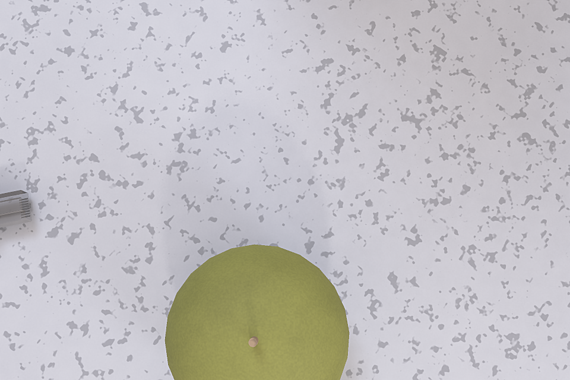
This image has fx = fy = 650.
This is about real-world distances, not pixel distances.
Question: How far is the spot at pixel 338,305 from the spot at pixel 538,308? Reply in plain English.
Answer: Approximately 91 mm.

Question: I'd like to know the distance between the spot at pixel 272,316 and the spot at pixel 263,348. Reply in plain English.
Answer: Straight line: 10 mm.

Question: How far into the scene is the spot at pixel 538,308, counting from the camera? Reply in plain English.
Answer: Maybe 253 mm.

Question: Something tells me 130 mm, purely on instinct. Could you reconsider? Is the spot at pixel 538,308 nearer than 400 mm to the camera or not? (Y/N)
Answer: Y

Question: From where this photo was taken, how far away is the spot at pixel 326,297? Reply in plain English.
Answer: It's 209 mm away.

